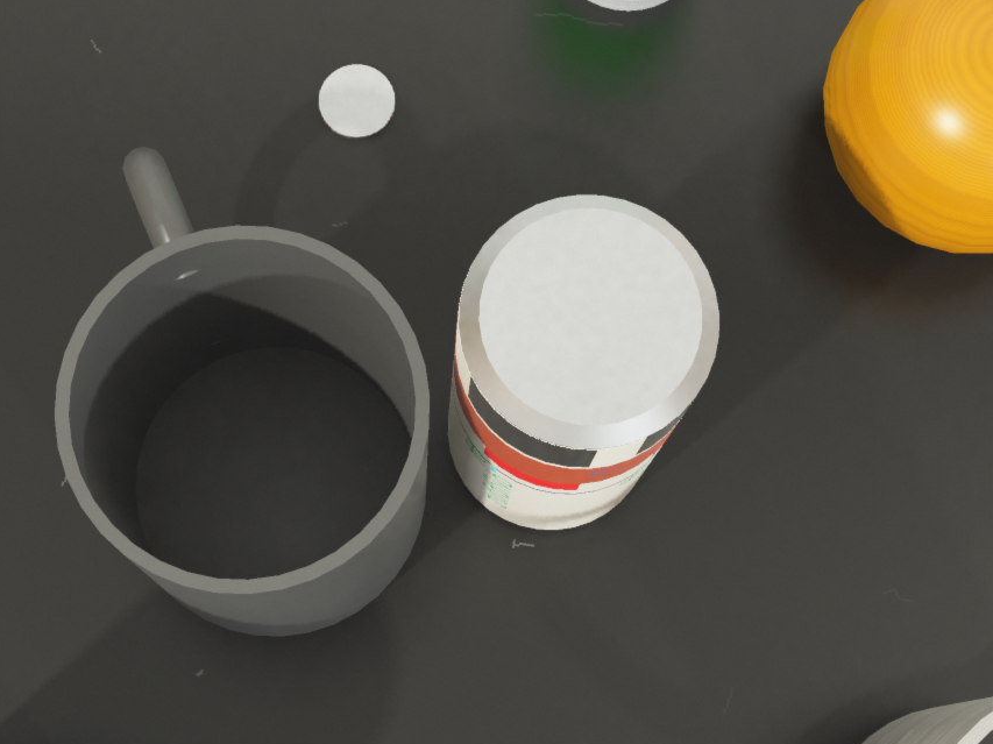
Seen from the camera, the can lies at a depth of 41.5cm.
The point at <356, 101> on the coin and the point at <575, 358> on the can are 17.2cm apart.
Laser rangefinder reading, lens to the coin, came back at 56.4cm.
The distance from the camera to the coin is 56.4cm.
